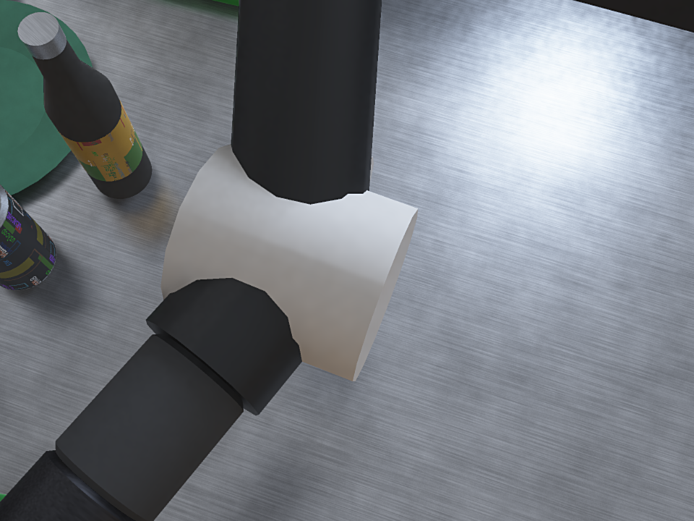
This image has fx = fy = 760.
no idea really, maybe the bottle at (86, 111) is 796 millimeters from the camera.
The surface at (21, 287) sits 721 millimeters from the camera.
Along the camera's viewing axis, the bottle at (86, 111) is 628 millimeters out.
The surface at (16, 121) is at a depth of 793 millimeters.
